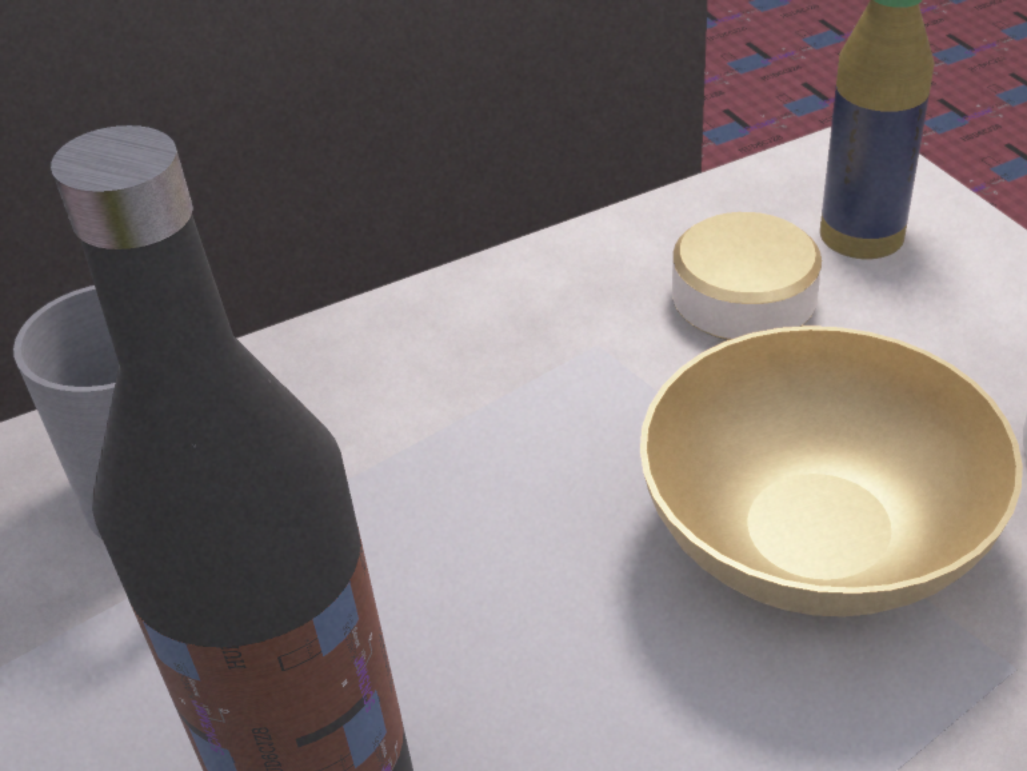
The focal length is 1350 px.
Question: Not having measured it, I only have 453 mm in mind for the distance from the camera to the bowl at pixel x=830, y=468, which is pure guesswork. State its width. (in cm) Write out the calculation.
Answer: Depth ≈ 62.3 cm
Edge pixels: (643, 470), (1022, 470)
Size in the image = 1022 - 643 = 379 px
Real size = depth × size in the image / focal length = 62.3 × 379 / 1350 = 17.5 cm
